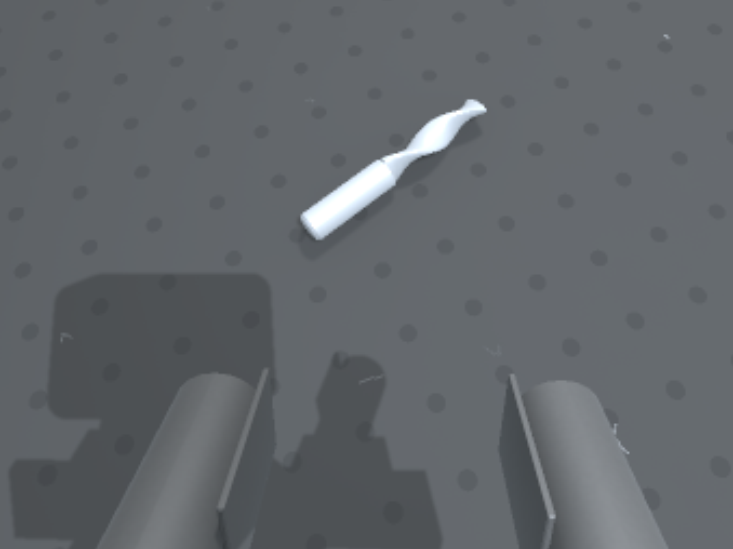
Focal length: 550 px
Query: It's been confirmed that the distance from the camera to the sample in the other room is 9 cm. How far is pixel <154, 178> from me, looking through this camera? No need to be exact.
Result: 24 cm
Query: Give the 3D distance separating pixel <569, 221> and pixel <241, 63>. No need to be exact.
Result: 17 cm
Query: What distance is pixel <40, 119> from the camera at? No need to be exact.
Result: 25 cm
